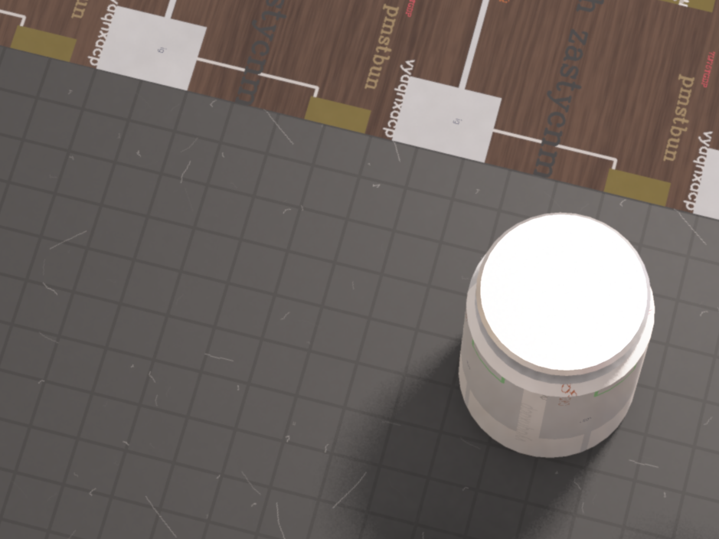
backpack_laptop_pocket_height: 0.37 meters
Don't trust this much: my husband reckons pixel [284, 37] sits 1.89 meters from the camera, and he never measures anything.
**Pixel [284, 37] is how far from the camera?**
about 2.3 meters

